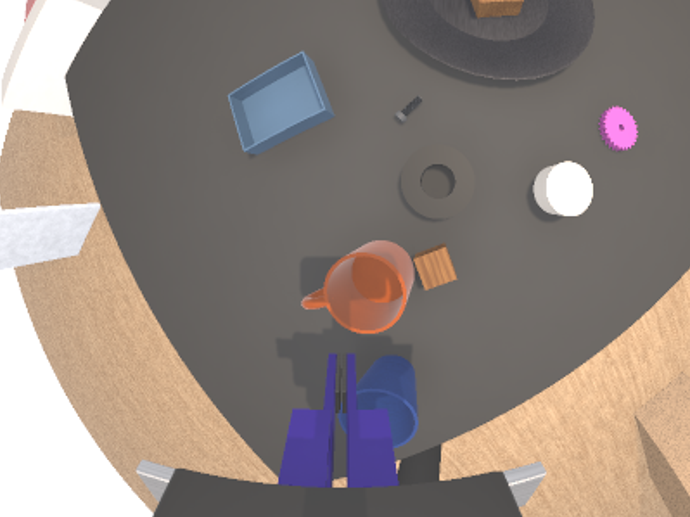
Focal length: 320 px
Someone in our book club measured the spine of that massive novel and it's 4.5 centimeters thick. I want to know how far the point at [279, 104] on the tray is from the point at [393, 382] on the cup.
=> ~30.8 centimeters
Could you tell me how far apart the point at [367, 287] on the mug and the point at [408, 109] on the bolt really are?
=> ~18.2 centimeters
